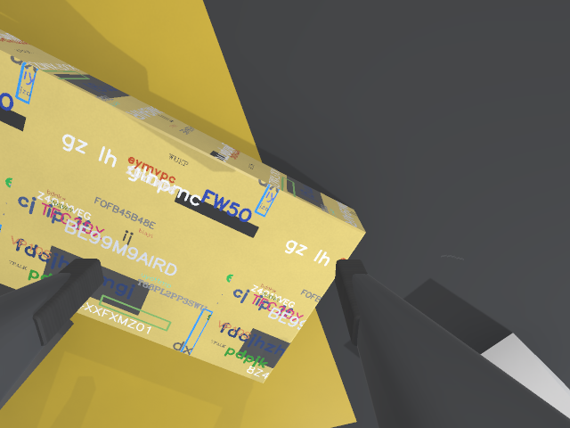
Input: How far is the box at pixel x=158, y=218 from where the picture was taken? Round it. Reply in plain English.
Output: Around 0.13 m.
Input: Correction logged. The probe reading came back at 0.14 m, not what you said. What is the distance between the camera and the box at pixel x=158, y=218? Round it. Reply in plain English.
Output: It's 0.14 m, as stated.
